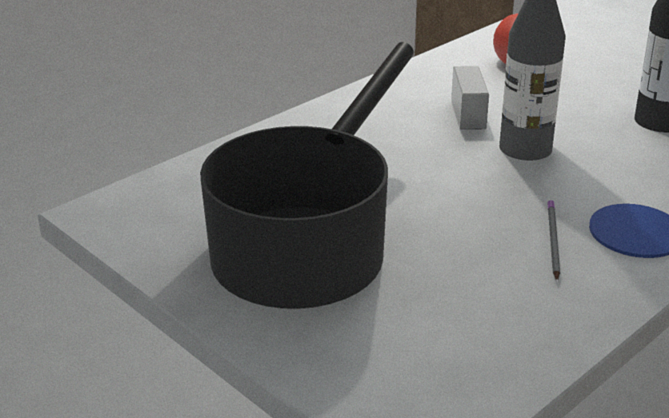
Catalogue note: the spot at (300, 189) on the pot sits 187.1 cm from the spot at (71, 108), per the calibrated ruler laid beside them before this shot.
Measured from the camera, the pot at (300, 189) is 100.5 cm away.
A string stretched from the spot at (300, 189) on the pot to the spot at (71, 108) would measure 187.1 cm.
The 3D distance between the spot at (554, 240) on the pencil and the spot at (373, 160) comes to 19.2 cm.
